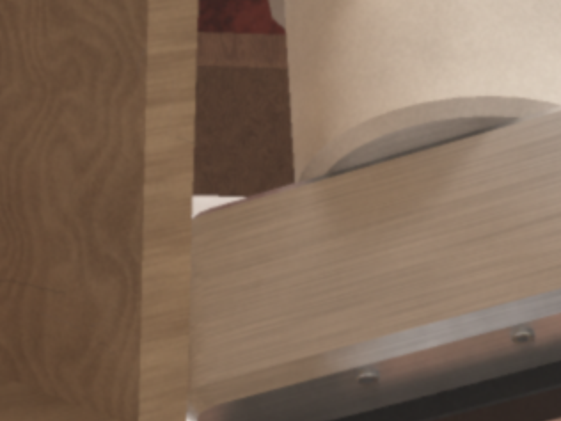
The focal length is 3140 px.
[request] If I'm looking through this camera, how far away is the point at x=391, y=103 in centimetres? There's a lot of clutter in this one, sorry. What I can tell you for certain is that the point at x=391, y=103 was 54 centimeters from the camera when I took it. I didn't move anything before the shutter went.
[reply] 54 centimeters
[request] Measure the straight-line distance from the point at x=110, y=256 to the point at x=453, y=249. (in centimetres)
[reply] 7.5 centimeters
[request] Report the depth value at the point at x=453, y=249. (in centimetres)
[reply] 52.9 centimeters
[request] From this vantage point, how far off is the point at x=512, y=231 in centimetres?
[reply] 52.5 centimeters
